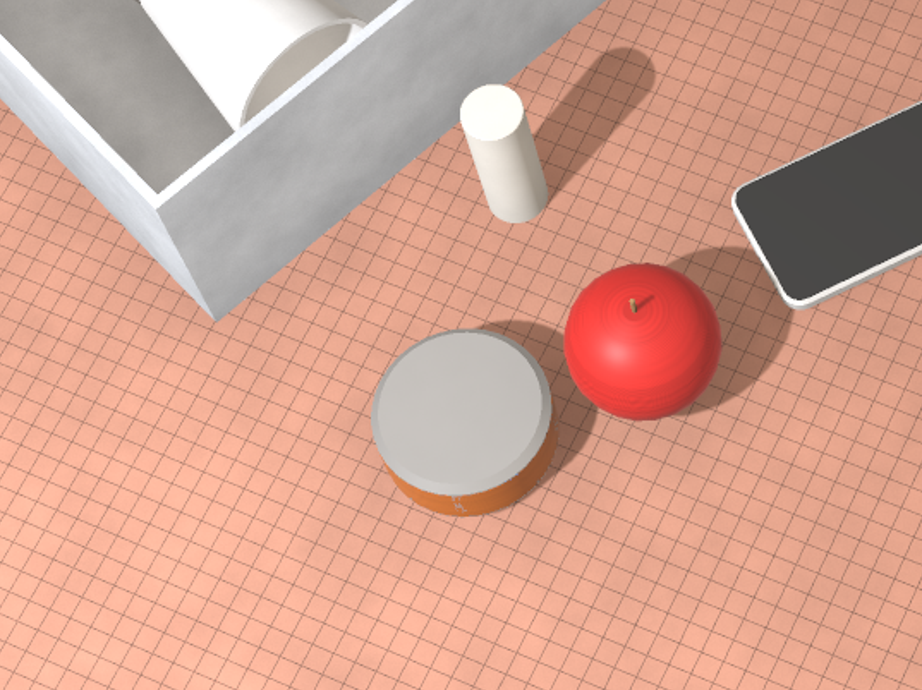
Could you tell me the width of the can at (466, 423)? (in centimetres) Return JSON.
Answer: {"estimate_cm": 8}
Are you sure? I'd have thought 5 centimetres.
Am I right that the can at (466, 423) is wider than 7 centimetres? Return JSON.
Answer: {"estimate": true}
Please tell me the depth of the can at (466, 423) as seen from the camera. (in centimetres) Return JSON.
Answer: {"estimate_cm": 146}
